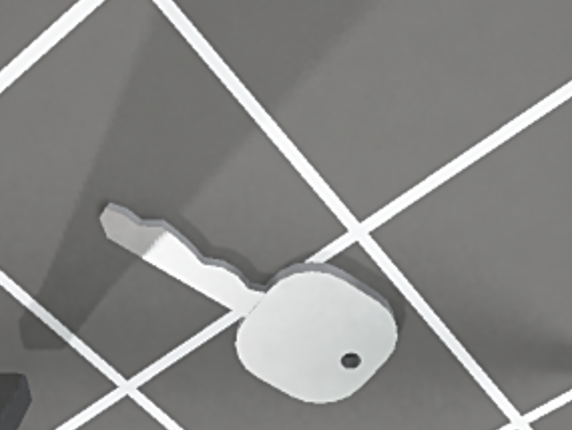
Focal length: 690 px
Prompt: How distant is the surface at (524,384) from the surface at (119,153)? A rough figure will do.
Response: 9 cm or so.

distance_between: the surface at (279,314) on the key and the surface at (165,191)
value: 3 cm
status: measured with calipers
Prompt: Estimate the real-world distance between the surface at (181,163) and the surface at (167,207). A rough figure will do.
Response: It comes to 1 cm.

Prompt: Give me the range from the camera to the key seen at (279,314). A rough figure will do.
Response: 13 cm.

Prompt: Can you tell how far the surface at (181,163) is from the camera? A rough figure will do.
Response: The camera is 12 cm from the surface at (181,163).

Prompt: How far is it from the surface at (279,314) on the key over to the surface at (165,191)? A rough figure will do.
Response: It comes to 3 cm.

